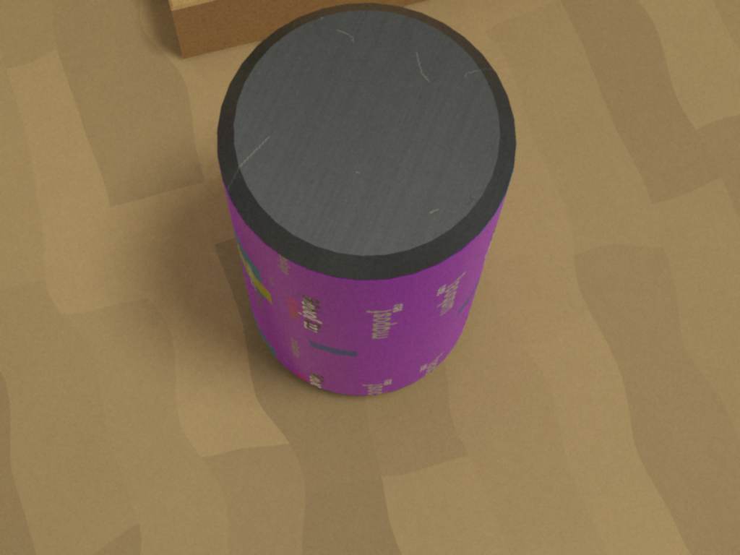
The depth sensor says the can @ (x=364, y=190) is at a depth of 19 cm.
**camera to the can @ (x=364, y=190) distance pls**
That's 19 cm.

